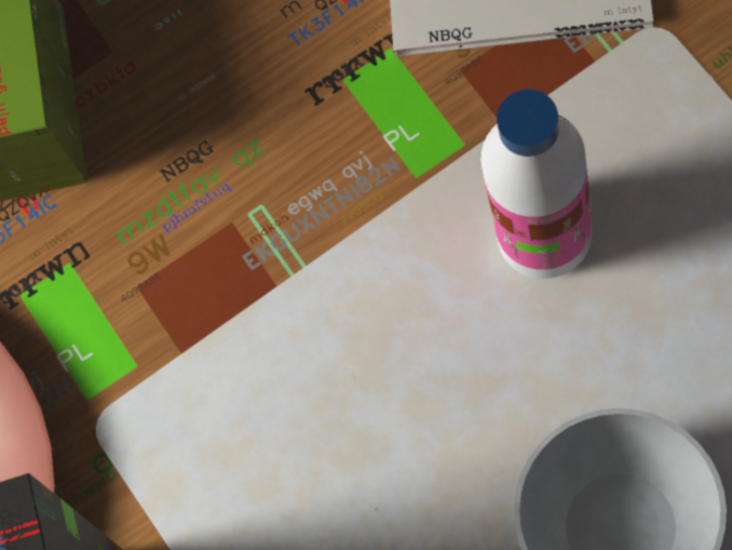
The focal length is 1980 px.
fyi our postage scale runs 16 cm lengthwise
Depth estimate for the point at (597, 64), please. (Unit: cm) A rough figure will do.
roughly 114 cm

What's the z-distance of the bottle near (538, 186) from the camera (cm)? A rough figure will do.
roughly 98 cm

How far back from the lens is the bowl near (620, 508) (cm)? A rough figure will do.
roughly 105 cm

